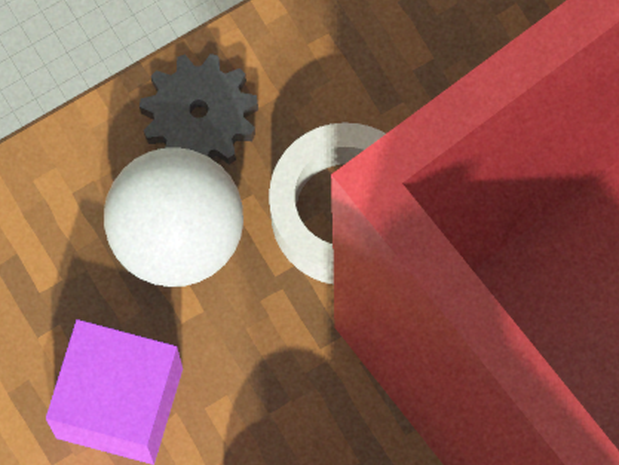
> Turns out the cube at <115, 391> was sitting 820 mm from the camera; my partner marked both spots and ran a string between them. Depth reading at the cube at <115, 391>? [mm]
820 mm.
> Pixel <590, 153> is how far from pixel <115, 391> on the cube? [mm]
159 mm.
